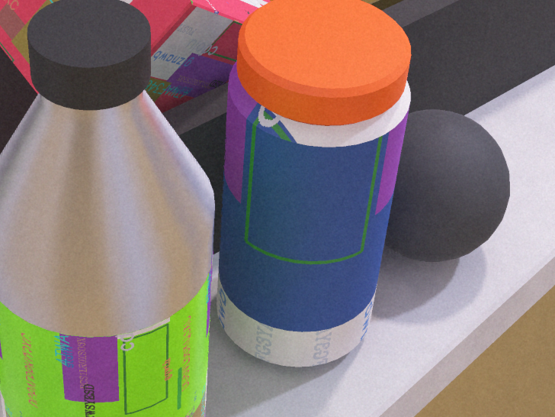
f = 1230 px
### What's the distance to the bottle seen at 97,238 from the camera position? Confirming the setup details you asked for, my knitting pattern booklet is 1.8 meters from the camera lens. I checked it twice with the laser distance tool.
I'd estimate 0.313 meters.

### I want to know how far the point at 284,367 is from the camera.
About 0.471 meters from the camera.

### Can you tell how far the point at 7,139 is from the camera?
Approximately 0.551 meters.

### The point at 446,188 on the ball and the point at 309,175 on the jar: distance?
My estimate is 0.095 meters.

